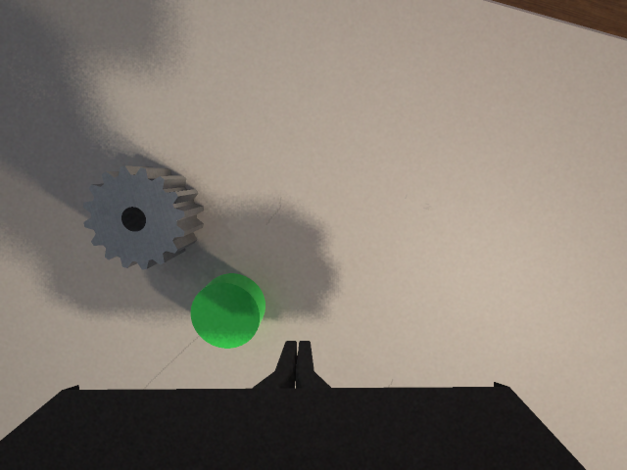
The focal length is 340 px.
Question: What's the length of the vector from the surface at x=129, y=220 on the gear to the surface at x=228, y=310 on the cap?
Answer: Around 6.4 centimeters.

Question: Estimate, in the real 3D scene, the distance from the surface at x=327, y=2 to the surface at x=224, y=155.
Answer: Around 8.5 centimeters.

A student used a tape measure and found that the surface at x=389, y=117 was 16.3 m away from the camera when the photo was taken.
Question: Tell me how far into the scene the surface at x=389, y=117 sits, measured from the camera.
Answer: 16.3 m can't be right. It looks like about 16.3 centimeters.

